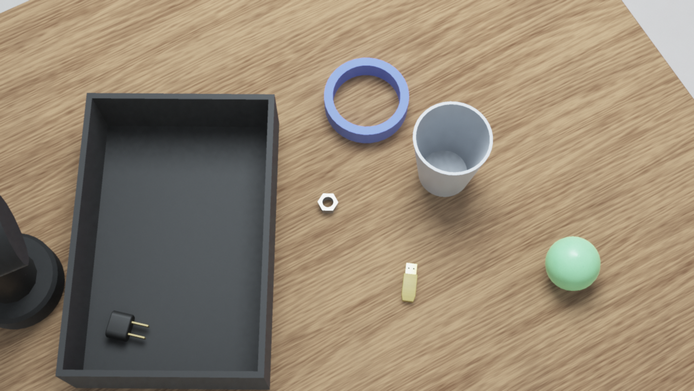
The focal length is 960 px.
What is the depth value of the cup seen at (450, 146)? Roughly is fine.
1.07 metres
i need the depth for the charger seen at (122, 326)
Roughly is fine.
1 metre
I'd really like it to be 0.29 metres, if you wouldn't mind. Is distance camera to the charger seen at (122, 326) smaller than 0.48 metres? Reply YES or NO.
NO
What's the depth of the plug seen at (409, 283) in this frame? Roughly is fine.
1.02 metres
